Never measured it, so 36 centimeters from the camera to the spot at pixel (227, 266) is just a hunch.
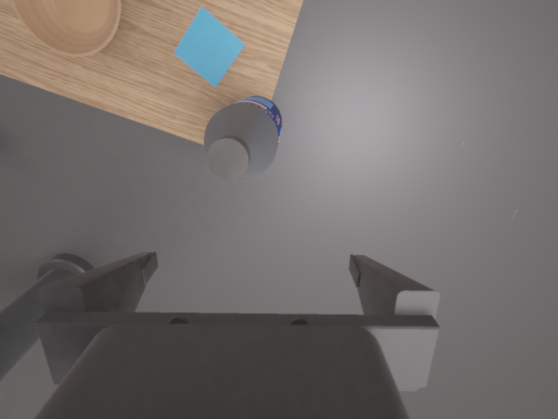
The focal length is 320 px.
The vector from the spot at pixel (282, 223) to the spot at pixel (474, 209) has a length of 27 centimeters.
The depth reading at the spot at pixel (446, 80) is 39 centimeters.
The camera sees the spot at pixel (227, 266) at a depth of 50 centimeters.
